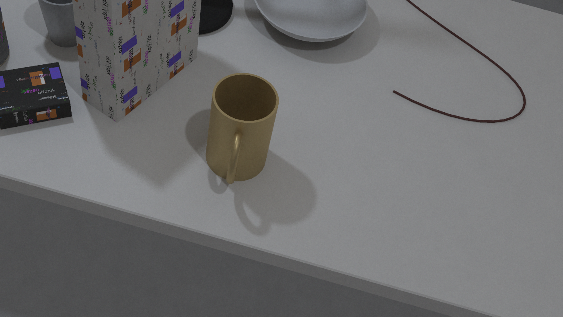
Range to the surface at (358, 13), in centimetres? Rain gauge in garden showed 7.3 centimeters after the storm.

107 centimeters

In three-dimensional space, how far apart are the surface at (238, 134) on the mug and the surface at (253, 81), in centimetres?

8 centimeters

